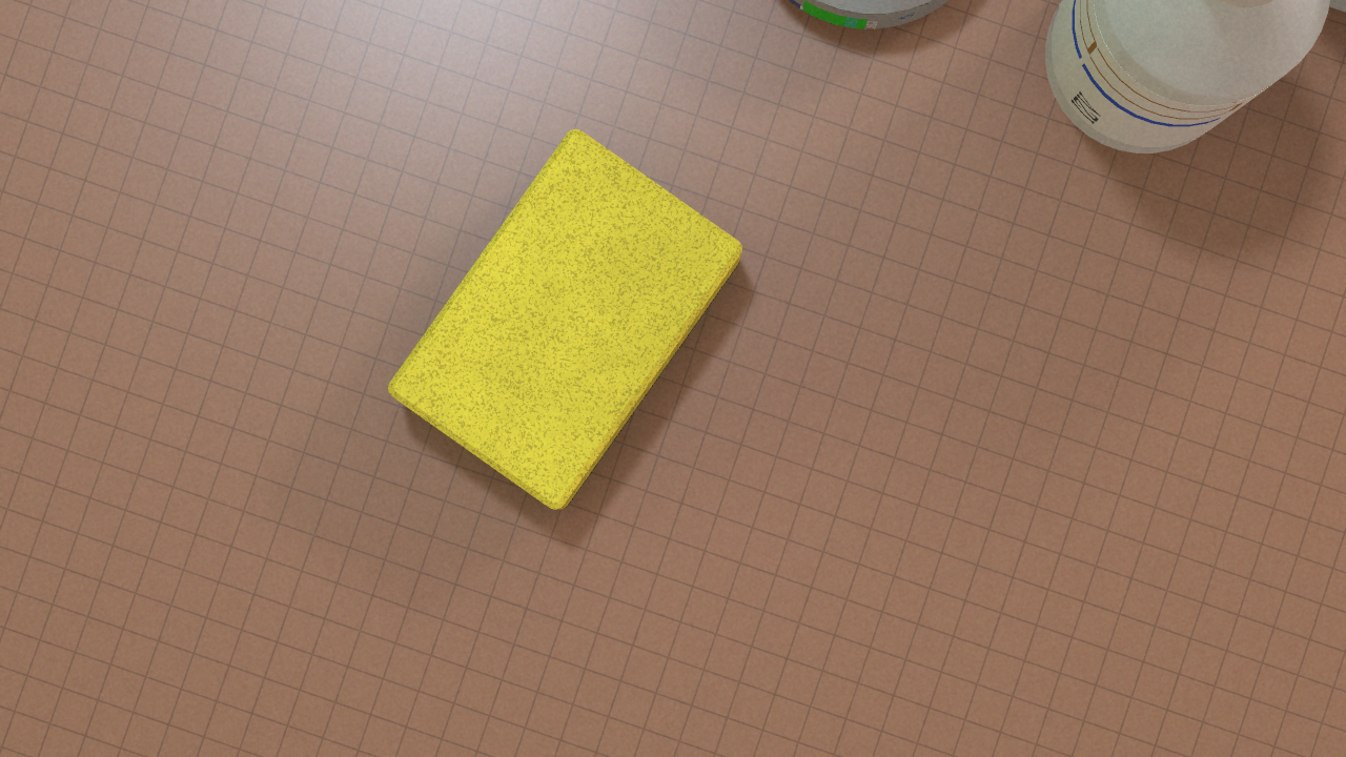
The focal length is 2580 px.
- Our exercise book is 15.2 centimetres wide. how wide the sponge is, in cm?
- Just about 6.9 centimeters.
